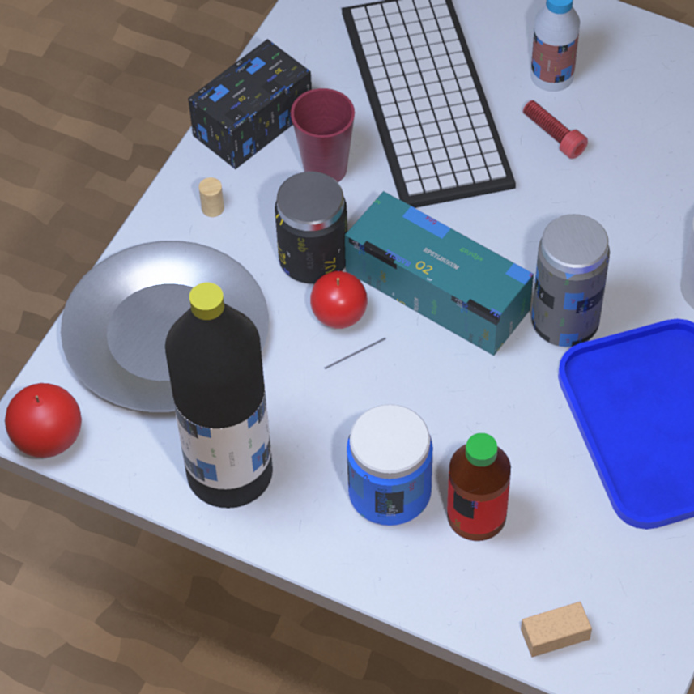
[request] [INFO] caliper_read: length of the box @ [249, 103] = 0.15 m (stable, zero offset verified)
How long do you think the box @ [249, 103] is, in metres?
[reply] 0.15
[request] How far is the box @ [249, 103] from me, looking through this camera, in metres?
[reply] 2.37
